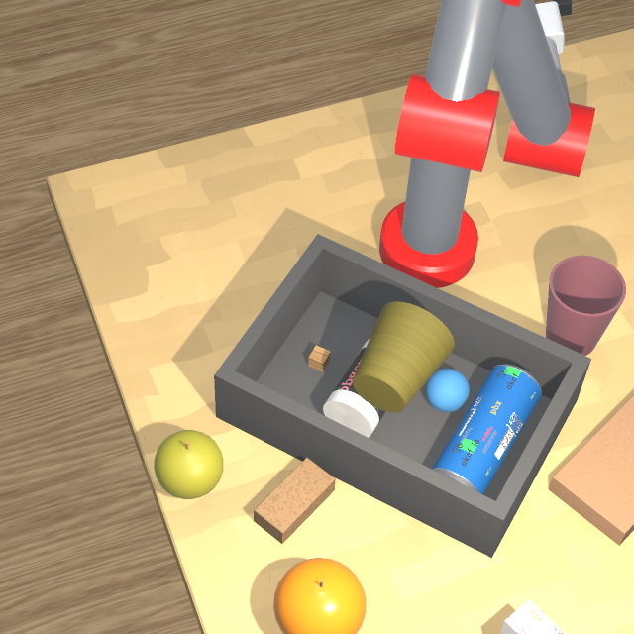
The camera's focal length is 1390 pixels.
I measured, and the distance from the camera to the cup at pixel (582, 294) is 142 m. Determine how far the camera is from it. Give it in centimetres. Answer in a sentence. 142 m can't be right. It looks like about 142 centimeters.
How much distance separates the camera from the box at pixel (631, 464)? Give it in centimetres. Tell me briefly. Roughly 132 centimeters.
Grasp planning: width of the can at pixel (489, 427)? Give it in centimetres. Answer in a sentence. That'd be about 5 centimeters.
